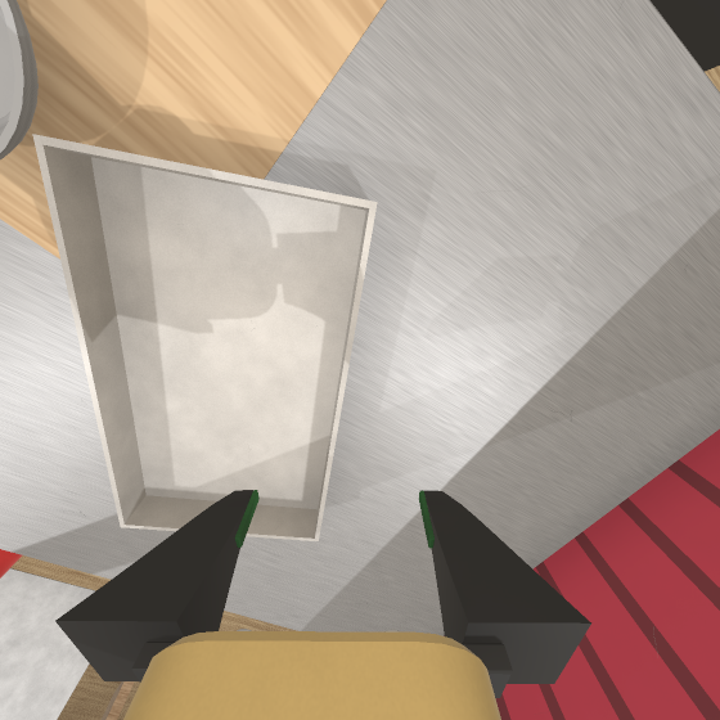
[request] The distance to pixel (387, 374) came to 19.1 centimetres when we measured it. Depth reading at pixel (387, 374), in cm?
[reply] The depth is 19.1 centimetres.
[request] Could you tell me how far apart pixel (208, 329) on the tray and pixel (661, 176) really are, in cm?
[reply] Straight line: 24.8 centimetres.
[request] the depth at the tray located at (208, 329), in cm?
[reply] That's 17 centimetres.
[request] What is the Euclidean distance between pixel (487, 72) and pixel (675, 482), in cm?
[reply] I get 29.9 centimetres.
